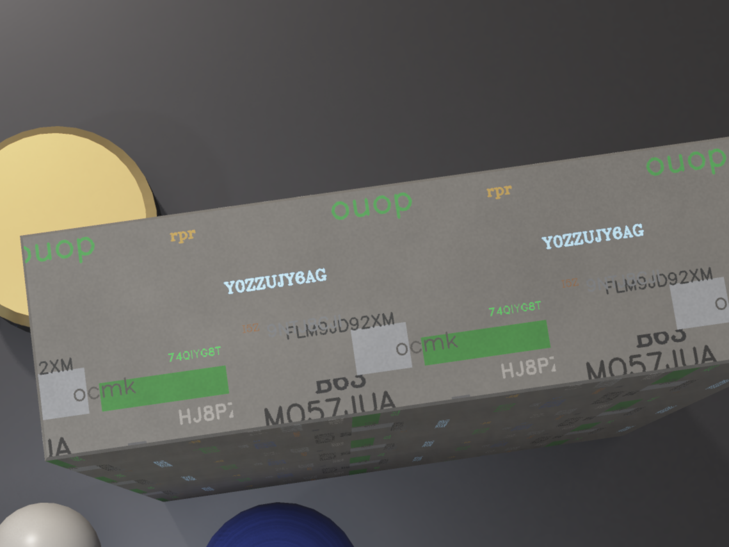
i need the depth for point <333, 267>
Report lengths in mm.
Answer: 427
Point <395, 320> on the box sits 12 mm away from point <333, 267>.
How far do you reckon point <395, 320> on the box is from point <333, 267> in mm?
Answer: 12
